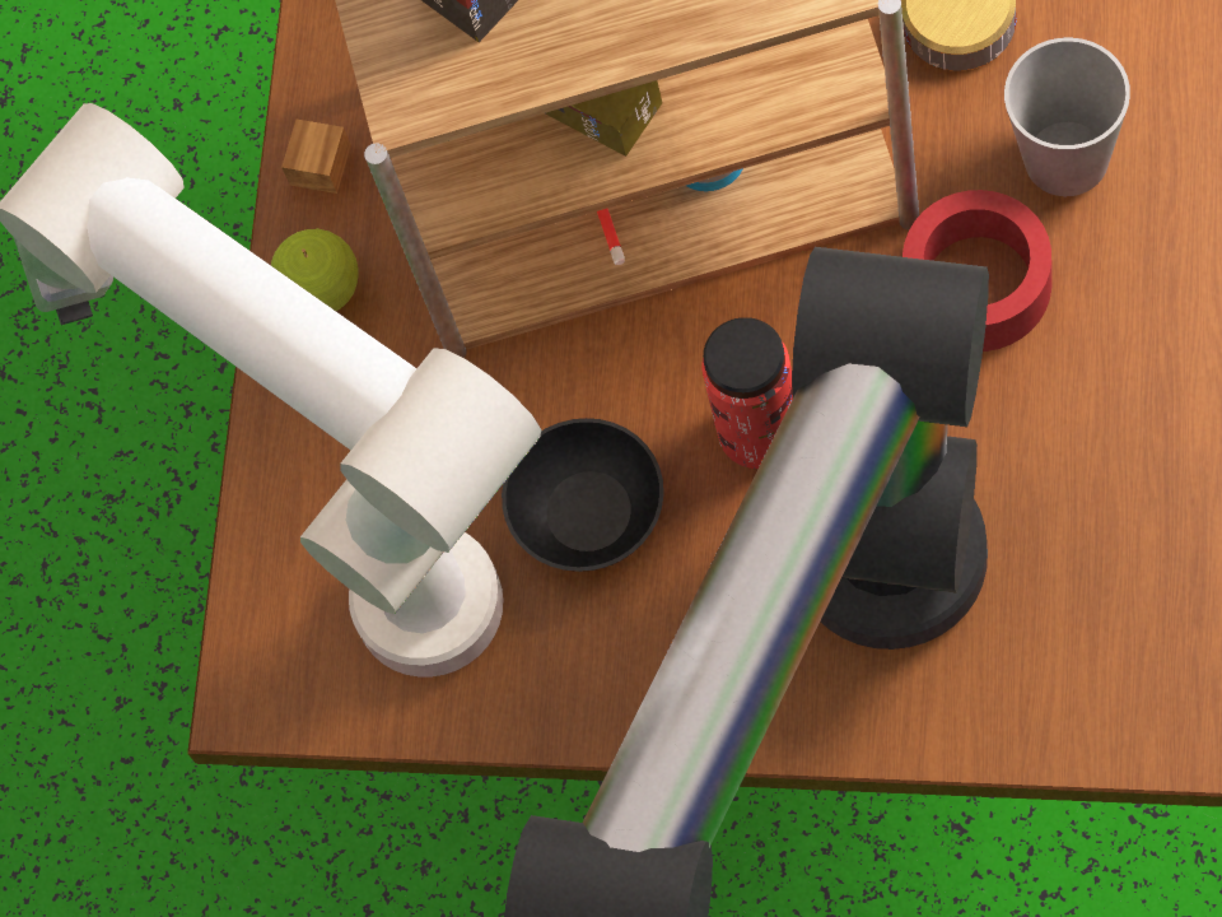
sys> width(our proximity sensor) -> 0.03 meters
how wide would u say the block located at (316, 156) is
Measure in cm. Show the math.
Distance: about 264.7 cm
Edges: (288, 148), (345, 164)
Span in pixels = sqrt((345 - 288)^2 + (164 - 148)^2) = 59 px
Focal length: about 3530 px
Real span = distance * span in pixels / focal length = 264.7 * 59 / 3530 = 4.4 cm
